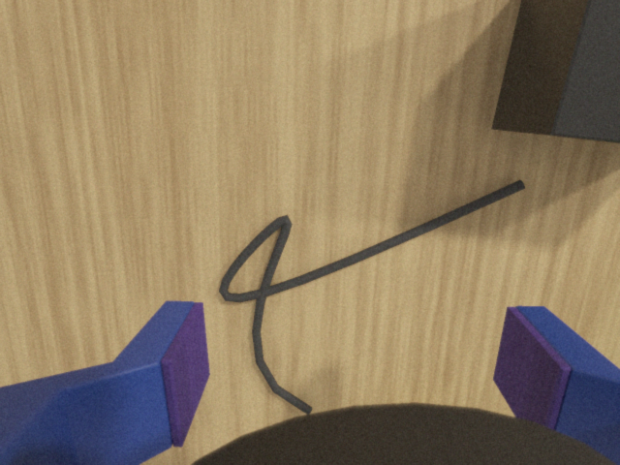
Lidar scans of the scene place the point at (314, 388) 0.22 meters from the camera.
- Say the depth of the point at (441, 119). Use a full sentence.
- The point at (441, 119) has a depth from the camera of 0.176 meters.
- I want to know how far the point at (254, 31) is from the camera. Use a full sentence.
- The camera depth at the point at (254, 31) is 0.169 meters.
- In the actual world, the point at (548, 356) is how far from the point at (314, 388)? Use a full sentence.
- A string stretched from the point at (548, 356) to the point at (314, 388) would measure 0.145 meters.
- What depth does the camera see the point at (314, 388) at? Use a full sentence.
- The range from the camera to the point at (314, 388) is 0.22 meters.
